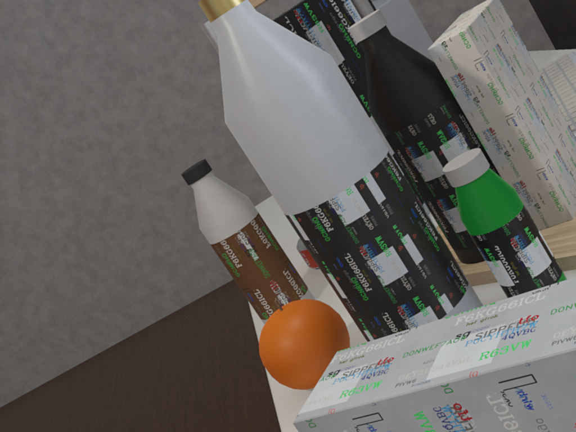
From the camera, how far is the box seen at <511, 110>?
Approx. 26.4 inches

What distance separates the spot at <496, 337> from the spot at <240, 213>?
Approx. 17.4 inches

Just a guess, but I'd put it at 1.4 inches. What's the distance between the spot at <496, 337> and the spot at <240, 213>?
Approx. 17.4 inches

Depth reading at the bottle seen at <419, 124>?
Approx. 27.1 inches

